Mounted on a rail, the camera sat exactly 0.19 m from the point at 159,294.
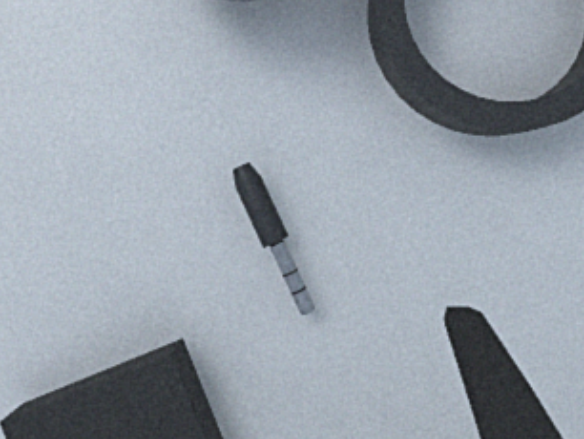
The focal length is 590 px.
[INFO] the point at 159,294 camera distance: 0.19 m
